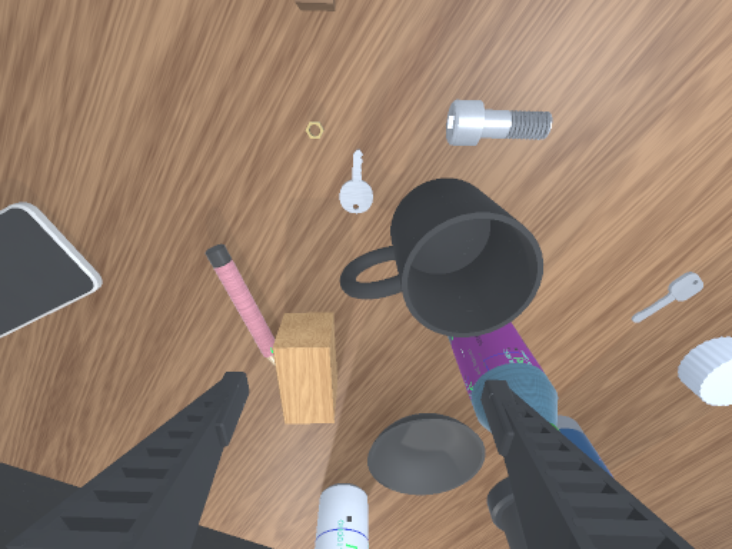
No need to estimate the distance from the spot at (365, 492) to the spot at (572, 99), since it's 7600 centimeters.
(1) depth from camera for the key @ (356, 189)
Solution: approximately 23.4 centimeters
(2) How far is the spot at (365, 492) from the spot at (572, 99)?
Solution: Roughly 40.6 centimeters. The 7600 centimeters figure must have the wrong number or unit.
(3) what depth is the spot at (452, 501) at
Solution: approximately 40.2 centimeters
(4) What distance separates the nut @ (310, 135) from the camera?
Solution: approximately 21.6 centimeters
